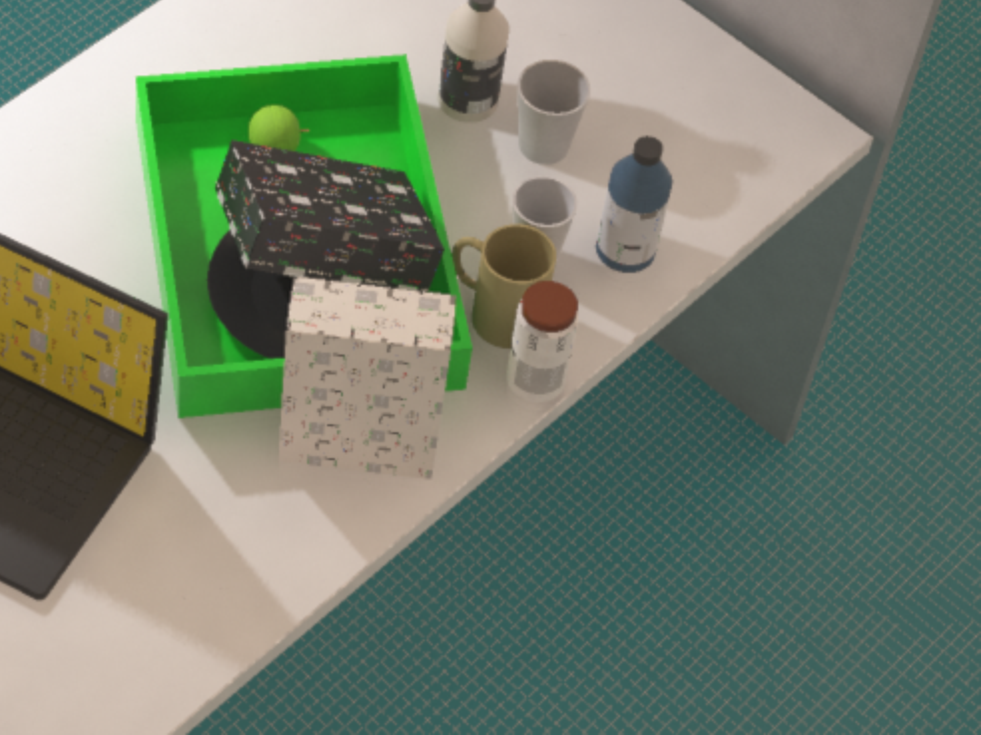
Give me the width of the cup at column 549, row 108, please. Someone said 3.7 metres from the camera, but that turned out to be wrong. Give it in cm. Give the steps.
Depth ≈ 287.9 cm
Edge pixels: (519, 112), (583, 112)
Apparent size = 583 - 519 = 64 px
Focal length ≈ 2670 px
Actual size = depth * apparent size / focal length = 287.9 * 64 / 2670 = 6.9 cm
